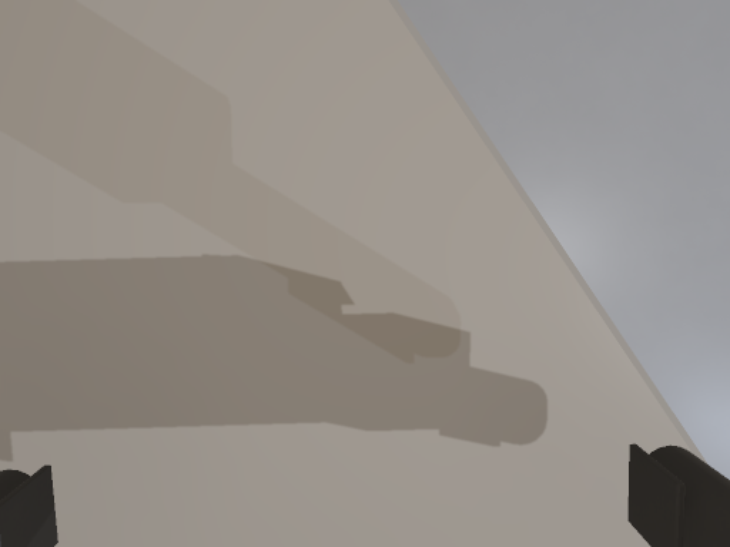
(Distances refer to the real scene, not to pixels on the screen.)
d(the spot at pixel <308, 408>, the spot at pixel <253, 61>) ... 7.5 cm
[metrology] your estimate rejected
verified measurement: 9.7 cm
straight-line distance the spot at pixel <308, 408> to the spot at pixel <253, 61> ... 9.7 cm
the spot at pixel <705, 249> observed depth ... 95.6 cm
